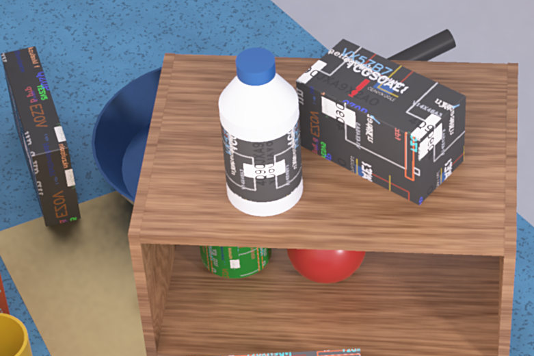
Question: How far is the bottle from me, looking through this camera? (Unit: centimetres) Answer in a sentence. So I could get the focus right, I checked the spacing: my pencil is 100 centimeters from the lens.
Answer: Its depth is about 143 centimeters.

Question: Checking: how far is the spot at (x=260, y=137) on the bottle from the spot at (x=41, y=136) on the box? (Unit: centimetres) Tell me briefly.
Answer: roughly 49 centimeters

